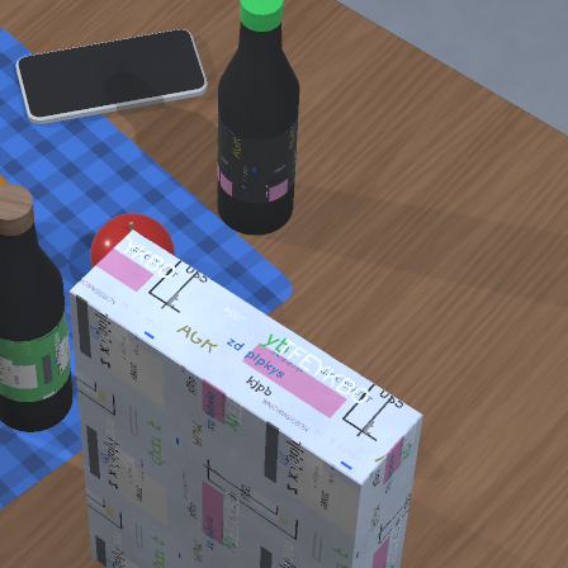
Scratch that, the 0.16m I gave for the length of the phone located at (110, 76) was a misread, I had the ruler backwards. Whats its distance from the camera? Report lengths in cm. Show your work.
True size ≈ 14.9 cm
Opposite edges: (21, 92), (199, 60)
Size in pixels = √((199 - 21)² + (92 - 60)²) = 181 px
Focal length ≈ 2110 px
Distance from the camera = focal length · true size / size in pixels = 2110 · 14.9 / 181 = 173.7 cm
